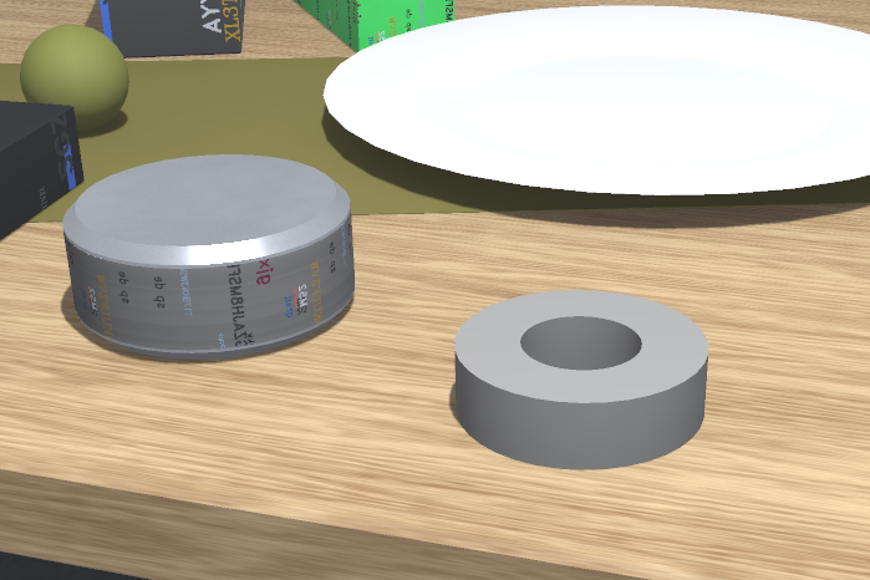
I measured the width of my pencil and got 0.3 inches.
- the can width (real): 3.2 inches
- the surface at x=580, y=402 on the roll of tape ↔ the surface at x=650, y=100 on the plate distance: 11.8 inches
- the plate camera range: 24.6 inches
